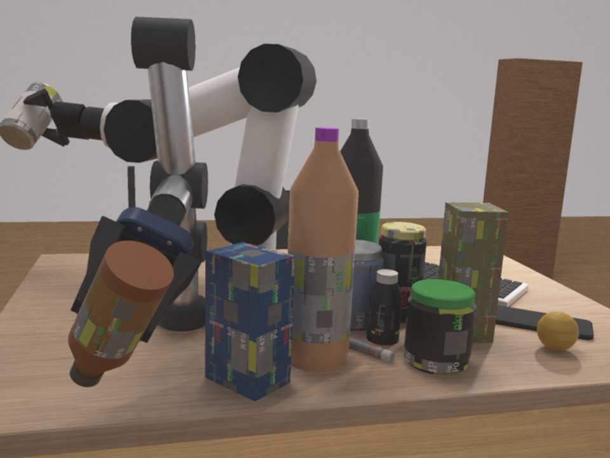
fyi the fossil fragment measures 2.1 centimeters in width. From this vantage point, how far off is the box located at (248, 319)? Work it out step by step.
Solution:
Actual span ≈ 10.6 cm
Edges: (205, 321), (291, 321)
Span in the image = 291 - 205 = 86 px
Focal length ≈ 600 px
Depth = focal length * actual span / span in the image = 600 * 10.6 / 86 = 74.0 cm
